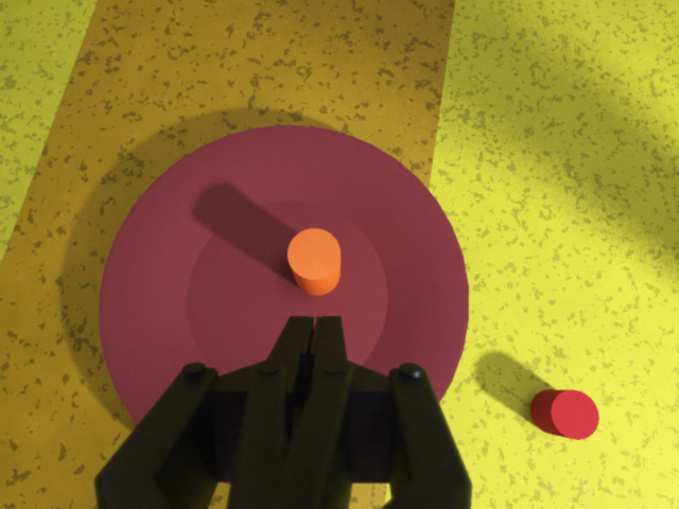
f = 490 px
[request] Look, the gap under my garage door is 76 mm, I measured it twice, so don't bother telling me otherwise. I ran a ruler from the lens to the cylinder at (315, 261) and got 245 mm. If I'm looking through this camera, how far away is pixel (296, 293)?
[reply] ~286 mm.
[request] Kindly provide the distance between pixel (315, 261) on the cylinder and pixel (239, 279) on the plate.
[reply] ~64 mm.
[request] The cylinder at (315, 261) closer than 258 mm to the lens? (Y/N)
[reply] Y.
